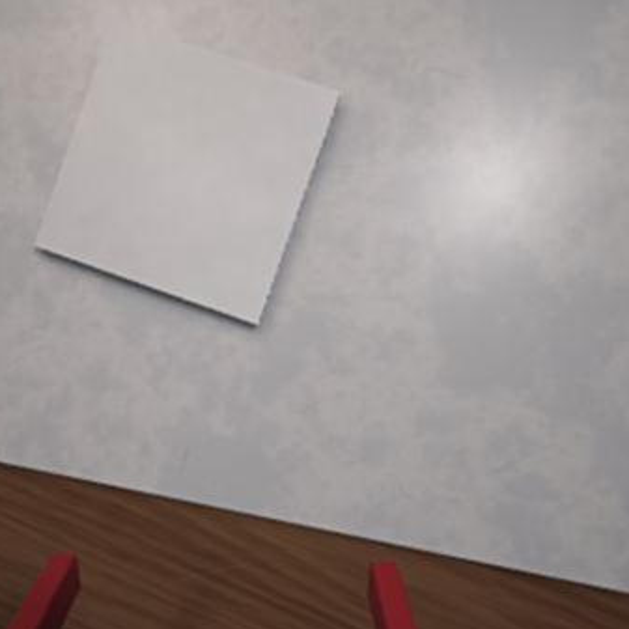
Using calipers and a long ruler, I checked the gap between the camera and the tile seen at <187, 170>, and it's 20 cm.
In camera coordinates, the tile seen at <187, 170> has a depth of 20 cm.
